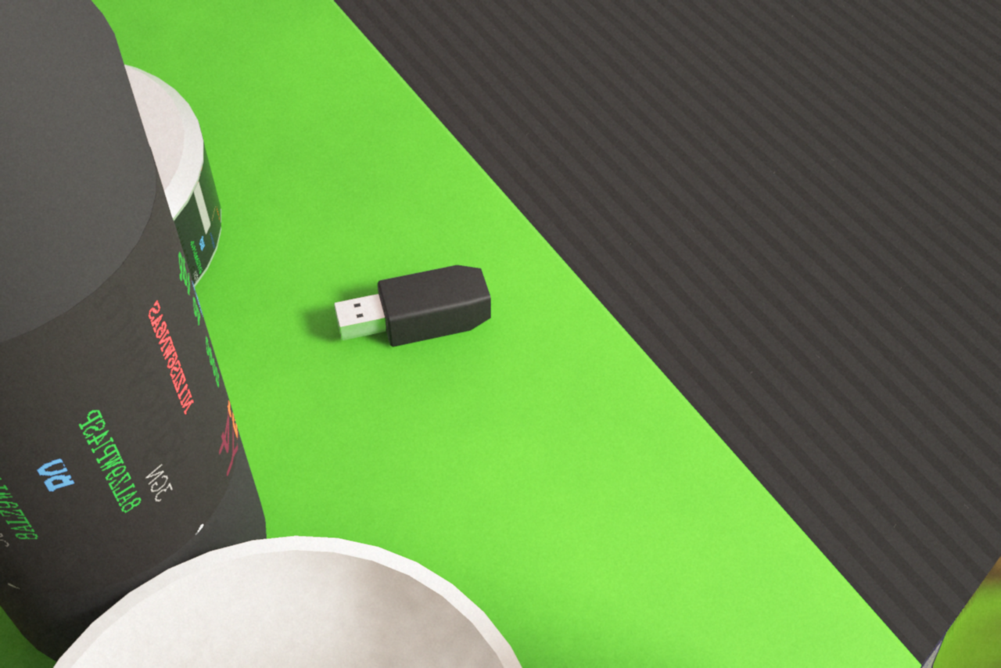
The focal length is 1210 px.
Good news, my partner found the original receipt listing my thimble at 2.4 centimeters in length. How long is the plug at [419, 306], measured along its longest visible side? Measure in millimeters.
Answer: 39 millimetres
